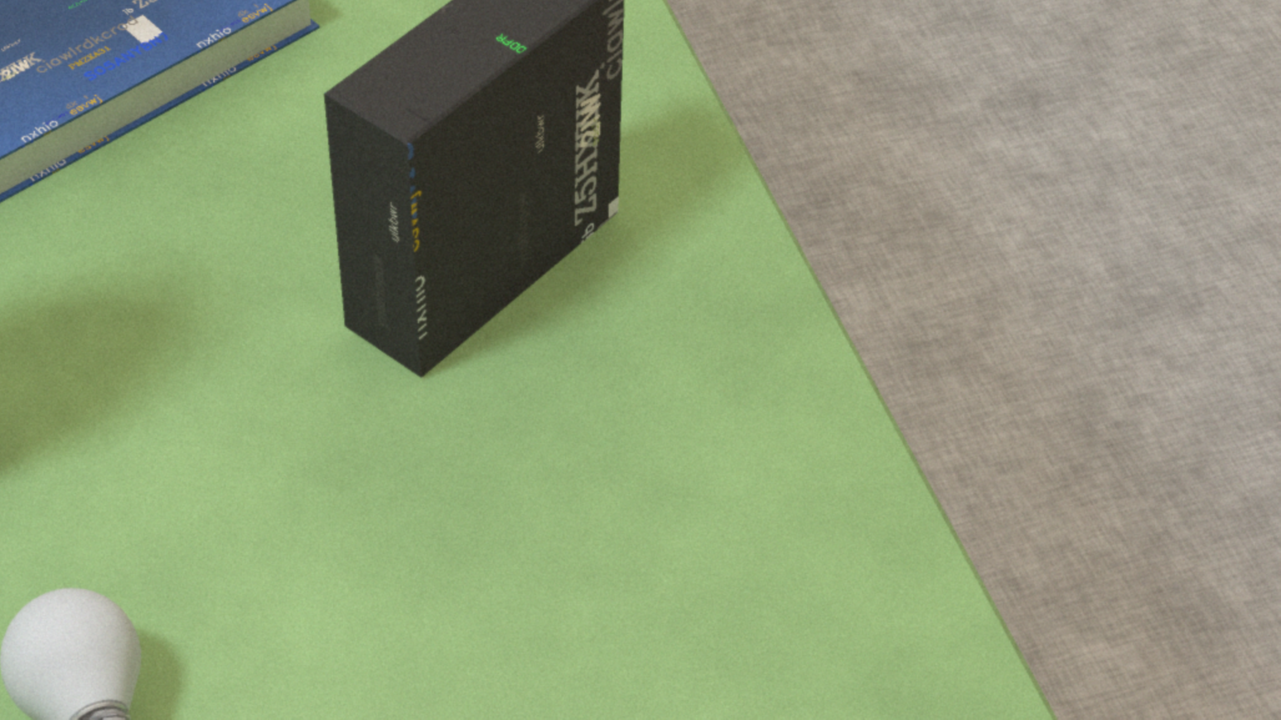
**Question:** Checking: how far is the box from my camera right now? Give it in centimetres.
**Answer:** Around 56 cm.

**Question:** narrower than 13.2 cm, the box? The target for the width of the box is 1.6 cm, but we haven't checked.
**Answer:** yep

